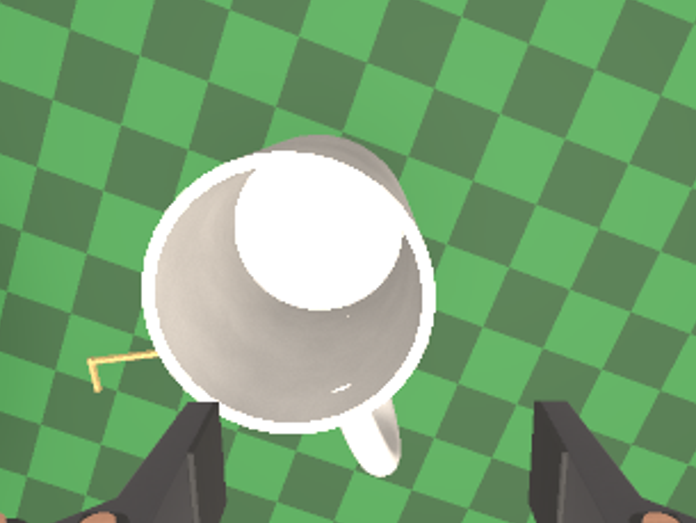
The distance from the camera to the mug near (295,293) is 25.6 cm.
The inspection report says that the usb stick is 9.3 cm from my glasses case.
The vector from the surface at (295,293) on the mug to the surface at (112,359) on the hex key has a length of 8.1 cm.
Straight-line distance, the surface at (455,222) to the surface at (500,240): 1.9 cm.
